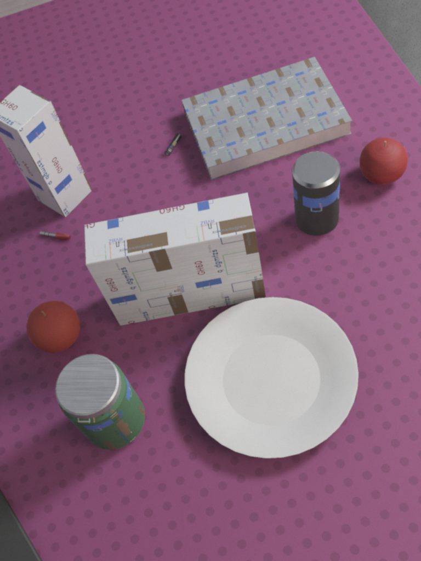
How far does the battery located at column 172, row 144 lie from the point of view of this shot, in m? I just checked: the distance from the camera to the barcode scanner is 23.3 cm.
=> 1.149
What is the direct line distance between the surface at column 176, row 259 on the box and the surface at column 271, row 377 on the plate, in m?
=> 0.207
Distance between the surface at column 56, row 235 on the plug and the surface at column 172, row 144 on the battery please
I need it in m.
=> 0.252
